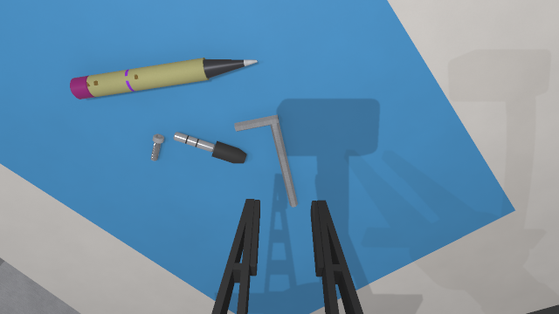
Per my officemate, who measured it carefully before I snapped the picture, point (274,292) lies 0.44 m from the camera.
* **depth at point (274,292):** 0.44 m
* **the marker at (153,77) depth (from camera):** 0.265 m
